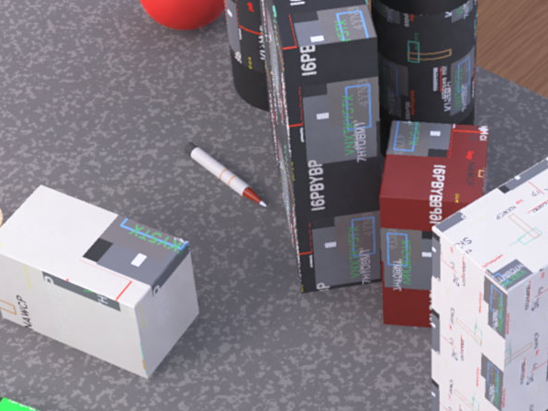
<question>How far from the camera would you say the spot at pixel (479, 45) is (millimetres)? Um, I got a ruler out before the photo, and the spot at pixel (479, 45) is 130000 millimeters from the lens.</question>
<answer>About 2496 millimeters, going by the photo. Is 130000 millimeters a typo?</answer>
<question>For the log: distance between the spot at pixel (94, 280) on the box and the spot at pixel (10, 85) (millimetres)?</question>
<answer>310 millimeters</answer>
